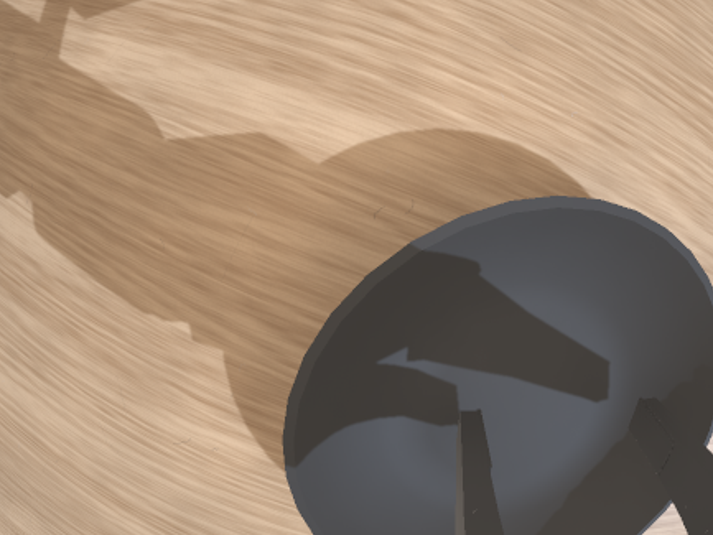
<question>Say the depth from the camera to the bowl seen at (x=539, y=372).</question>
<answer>0.122 m.</answer>
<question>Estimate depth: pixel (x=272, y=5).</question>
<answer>0.114 m.</answer>
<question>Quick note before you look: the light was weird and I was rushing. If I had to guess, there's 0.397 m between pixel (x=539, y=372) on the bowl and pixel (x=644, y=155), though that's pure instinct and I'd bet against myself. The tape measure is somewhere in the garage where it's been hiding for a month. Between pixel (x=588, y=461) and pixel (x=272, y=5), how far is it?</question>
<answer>0.204 m.</answer>
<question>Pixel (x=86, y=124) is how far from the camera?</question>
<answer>0.123 m.</answer>
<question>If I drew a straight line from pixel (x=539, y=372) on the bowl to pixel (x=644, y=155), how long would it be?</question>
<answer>0.088 m.</answer>
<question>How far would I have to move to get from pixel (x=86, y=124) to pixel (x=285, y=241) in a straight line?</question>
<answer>0.093 m.</answer>
